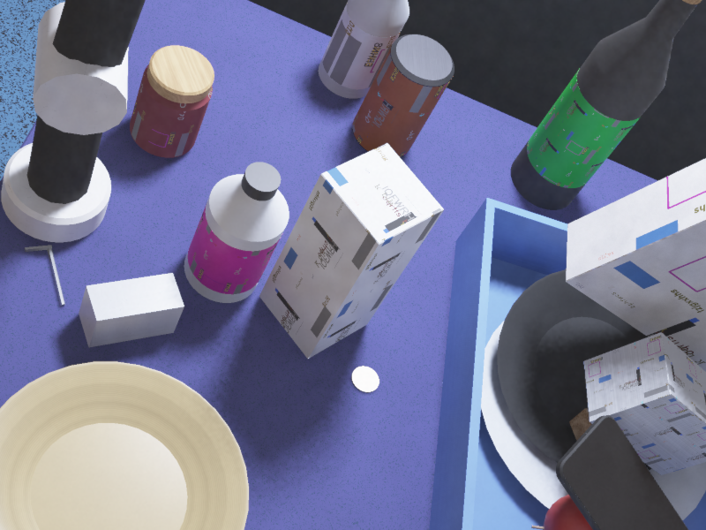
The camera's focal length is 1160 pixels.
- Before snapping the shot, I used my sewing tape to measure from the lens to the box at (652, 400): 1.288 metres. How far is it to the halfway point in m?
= 0.644
